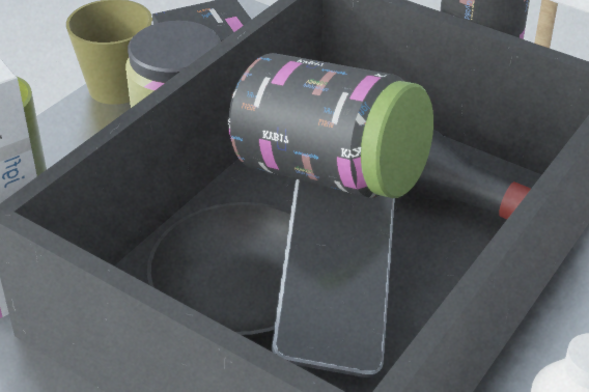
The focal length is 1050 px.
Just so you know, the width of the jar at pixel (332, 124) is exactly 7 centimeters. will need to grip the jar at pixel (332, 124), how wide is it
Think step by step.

Physical size = 7.0 cm, as given
So the width is 7.0 cm.
